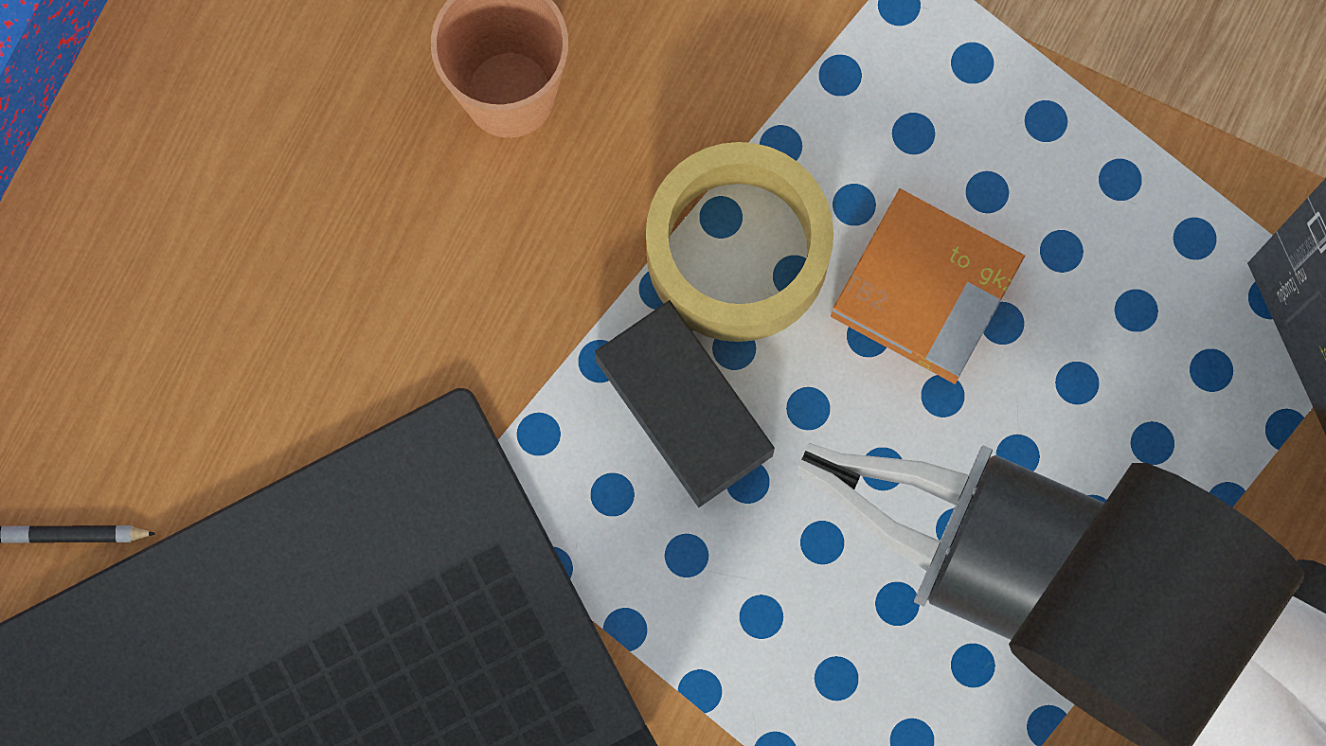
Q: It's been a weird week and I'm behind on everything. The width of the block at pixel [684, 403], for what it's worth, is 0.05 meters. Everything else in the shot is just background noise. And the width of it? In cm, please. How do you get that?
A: Physical size = 5.0 cm (from the question)
There's nothing to calculate: the width is 5.0 cm.
